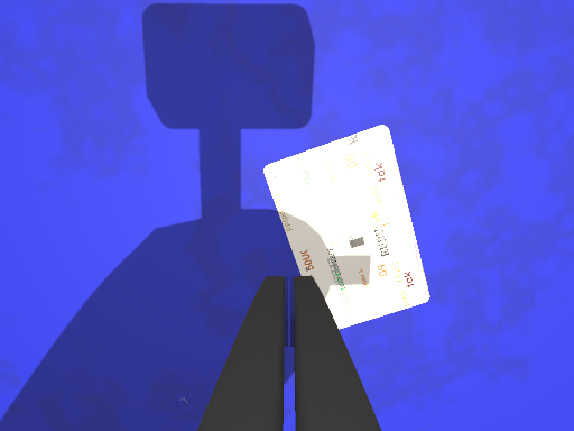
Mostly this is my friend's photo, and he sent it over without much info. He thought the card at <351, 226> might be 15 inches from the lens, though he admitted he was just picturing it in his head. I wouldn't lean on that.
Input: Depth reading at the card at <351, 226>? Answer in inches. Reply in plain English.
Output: The card at <351, 226> has a depth from the camera of 5.7 inches.
